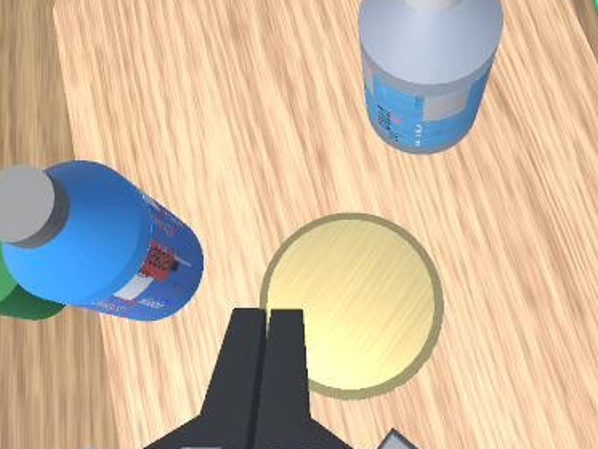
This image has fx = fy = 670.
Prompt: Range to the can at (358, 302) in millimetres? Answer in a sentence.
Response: Its depth is about 267 millimetres.

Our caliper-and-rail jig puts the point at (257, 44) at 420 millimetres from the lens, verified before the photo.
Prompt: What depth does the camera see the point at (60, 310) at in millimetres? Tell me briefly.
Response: Depth: 397 millimetres.

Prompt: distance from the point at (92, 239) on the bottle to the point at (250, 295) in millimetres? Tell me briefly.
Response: 126 millimetres

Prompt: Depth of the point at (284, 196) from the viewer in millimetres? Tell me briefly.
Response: 395 millimetres from the camera.

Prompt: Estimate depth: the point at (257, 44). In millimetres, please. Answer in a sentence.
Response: That's given as 420 millimetres.

